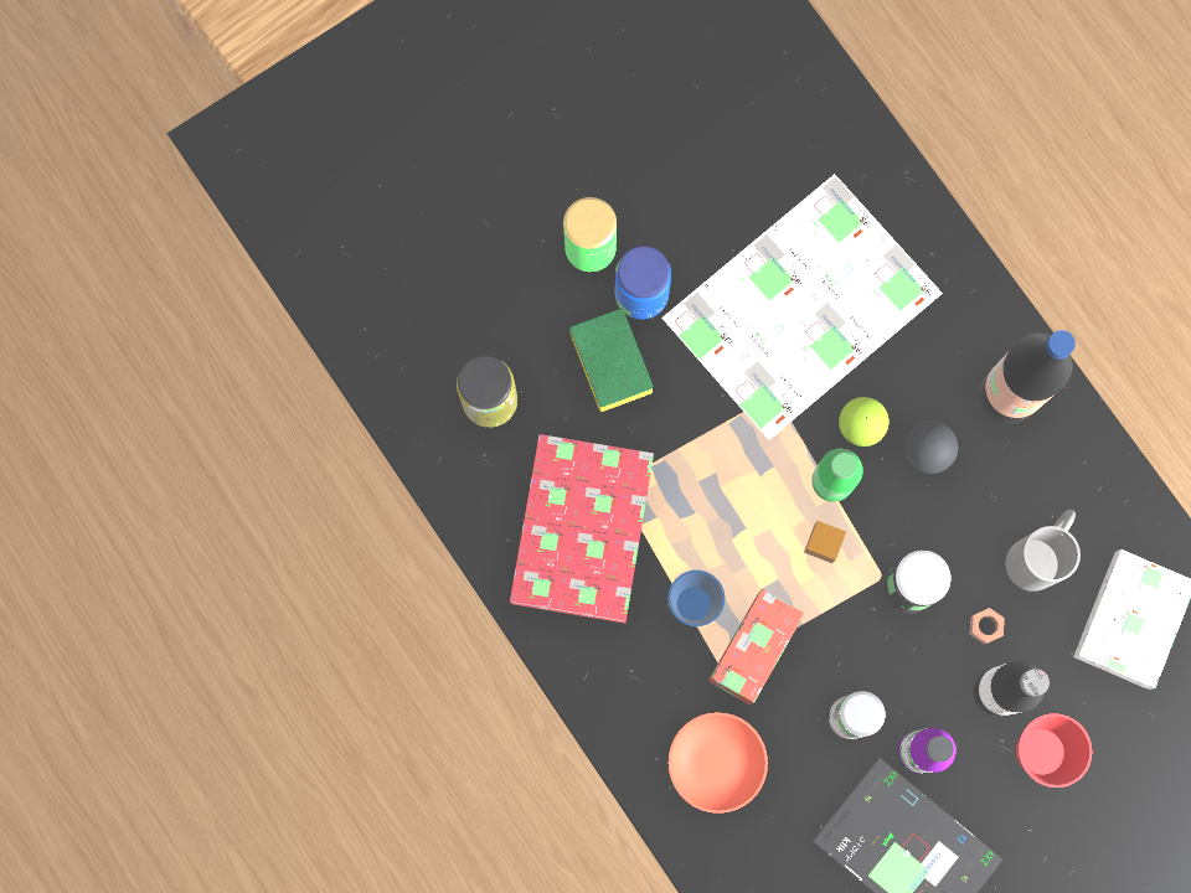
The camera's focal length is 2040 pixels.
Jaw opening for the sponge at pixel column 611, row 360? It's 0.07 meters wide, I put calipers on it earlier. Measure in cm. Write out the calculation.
True size = 7.0 cm, as given
No estimate is needed, so the answer is 7.0 cm.
